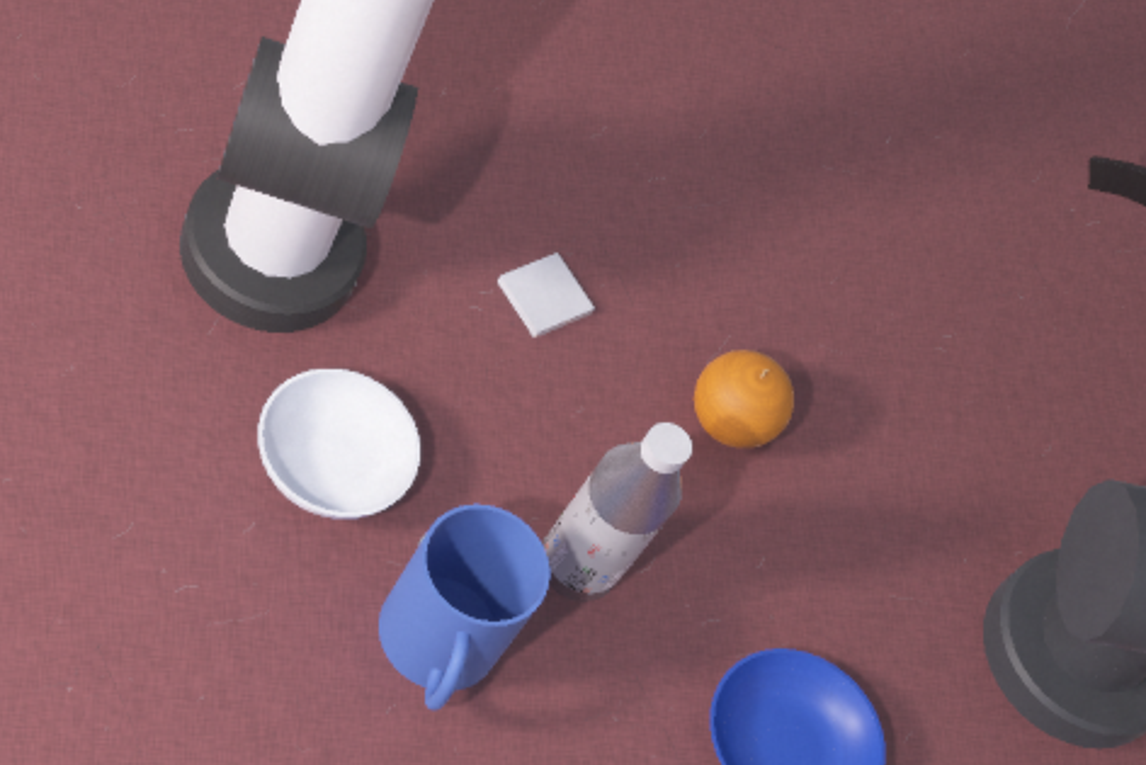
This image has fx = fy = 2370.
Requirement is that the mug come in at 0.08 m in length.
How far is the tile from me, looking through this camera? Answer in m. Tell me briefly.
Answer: Estimated at 1.76 m.
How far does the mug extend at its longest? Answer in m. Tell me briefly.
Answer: About 0.13 m, I think.
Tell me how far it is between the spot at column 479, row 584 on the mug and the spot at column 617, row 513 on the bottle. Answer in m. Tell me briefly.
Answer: Straight line: 0.13 m.
